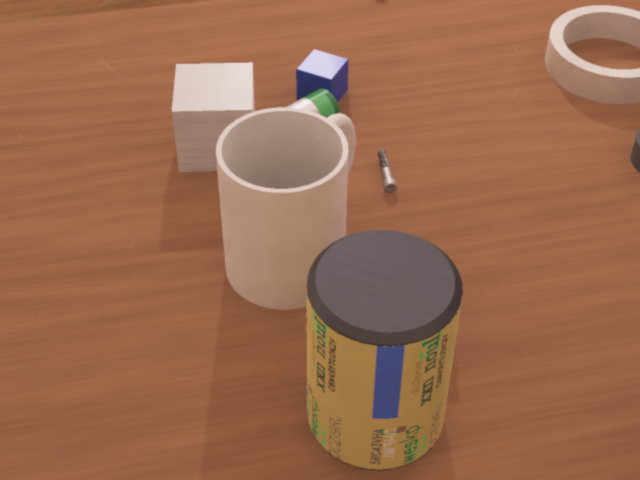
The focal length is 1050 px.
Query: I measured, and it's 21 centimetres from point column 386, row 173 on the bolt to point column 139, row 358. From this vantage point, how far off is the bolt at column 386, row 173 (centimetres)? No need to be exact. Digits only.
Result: 69
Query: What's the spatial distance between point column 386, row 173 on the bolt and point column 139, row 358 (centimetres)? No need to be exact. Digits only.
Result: 21
